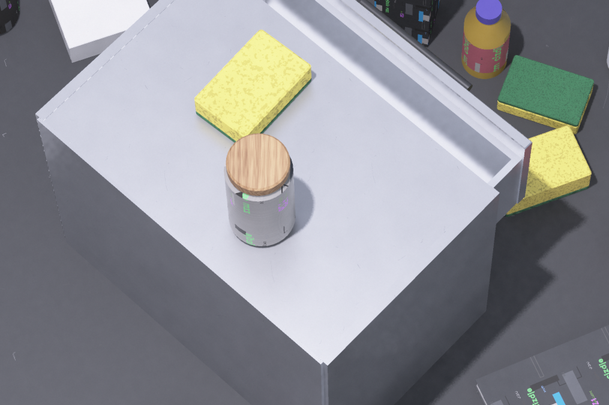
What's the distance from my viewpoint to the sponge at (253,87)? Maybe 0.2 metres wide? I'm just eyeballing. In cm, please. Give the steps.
Actual size ≈ 7.7 cm
Edge pixels: (226, 64), (280, 114)
Size in pixels = sqrt((280 - 226)^2 + (114 - 64)^2) = 74 px
Focal length ≈ 2670 px
Distance from the camera = focal length * actual size / size in pixels = 2670 * 7.7 / 74 = 277.8 cm
